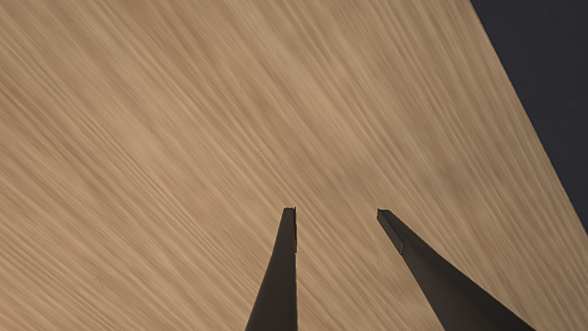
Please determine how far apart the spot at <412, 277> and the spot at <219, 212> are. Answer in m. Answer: Approx. 0.149 metres
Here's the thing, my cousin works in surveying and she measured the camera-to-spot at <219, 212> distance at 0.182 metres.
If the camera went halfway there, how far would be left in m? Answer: 0.091 metres
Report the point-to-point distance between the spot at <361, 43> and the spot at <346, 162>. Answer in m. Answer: Approx. 0.071 metres
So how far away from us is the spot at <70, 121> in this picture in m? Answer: Approx. 0.163 metres
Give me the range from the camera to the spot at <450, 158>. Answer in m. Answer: Approx. 0.174 metres
